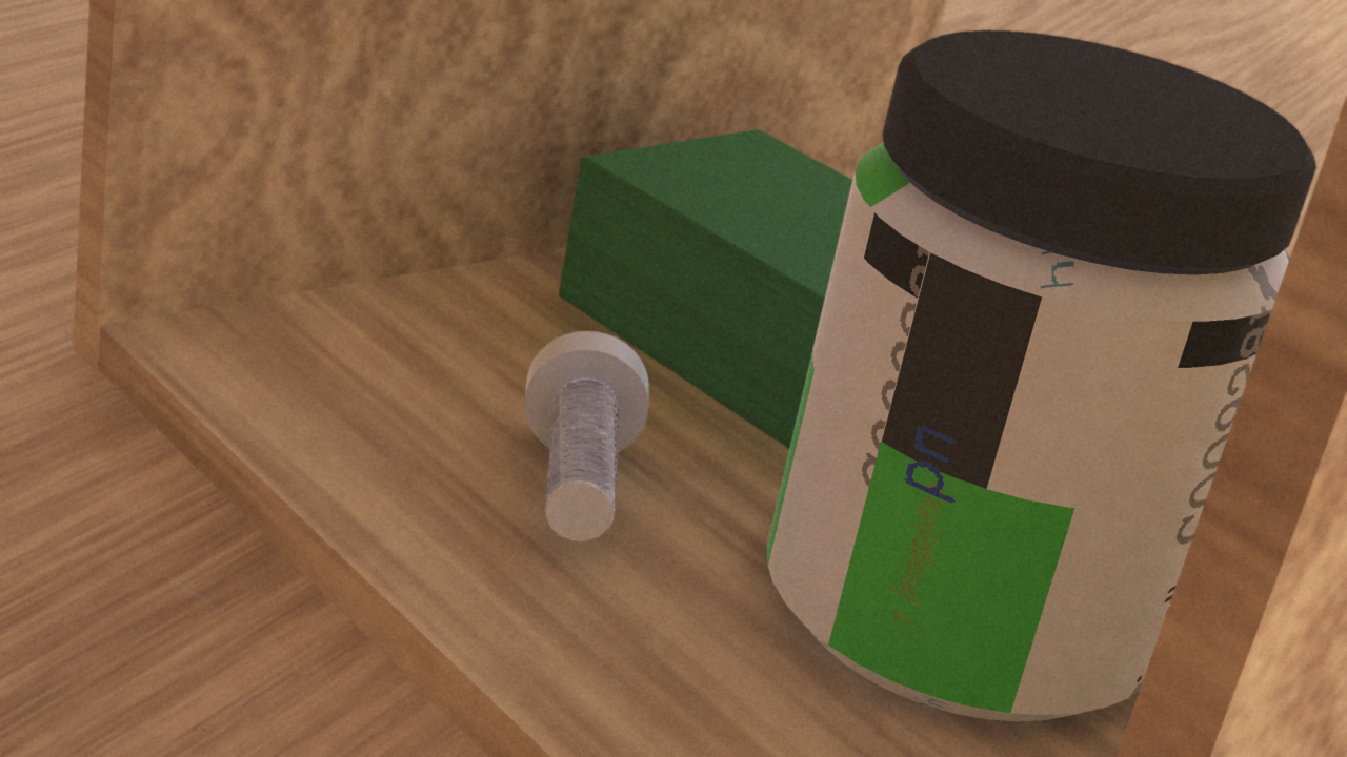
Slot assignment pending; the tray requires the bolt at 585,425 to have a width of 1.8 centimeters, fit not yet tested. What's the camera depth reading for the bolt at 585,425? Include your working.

Actual span ≈ 1.8 cm
Edge pixels: (535, 433), (635, 439)
Apparent span = √((635 - 535)² + (439 - 433)²) = 100 px
Focal length ≈ 2010 px
Depth = focal length · actual span / apparent span = 2010 · 1.8 / 100 = 36.2 cm
